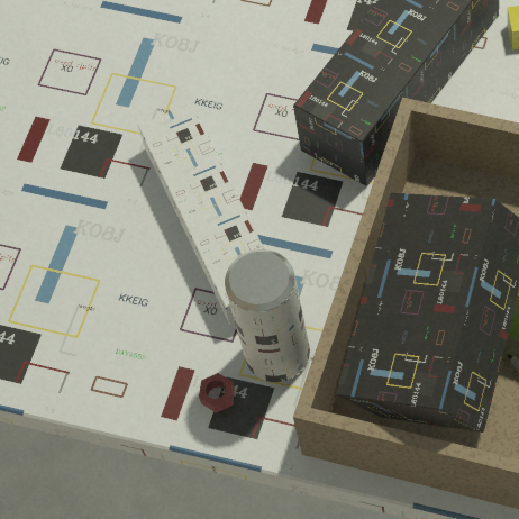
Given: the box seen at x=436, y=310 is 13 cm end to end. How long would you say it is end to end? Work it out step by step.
True size = 13.0 cm, as given
Answer: 13.0 cm
